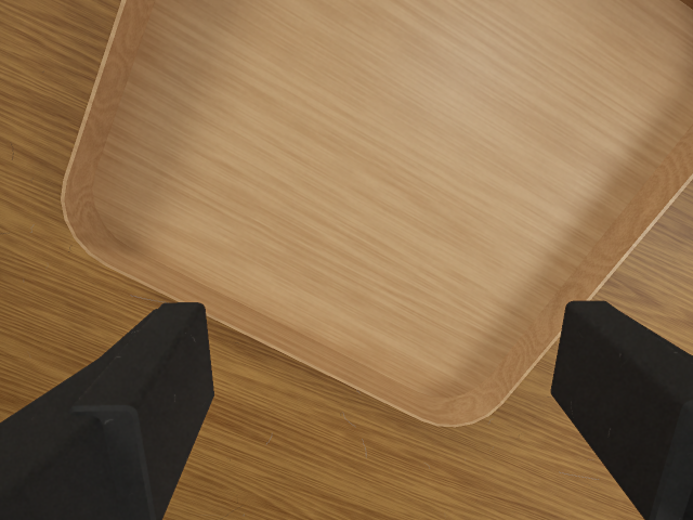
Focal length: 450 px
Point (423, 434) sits 0.34 m from the camera.
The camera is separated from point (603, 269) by 0.27 m.
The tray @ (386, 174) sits 0.27 m from the camera.
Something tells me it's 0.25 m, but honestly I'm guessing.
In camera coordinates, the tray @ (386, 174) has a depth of 0.27 m.
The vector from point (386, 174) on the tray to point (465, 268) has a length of 0.08 m.
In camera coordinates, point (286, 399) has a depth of 0.34 m.
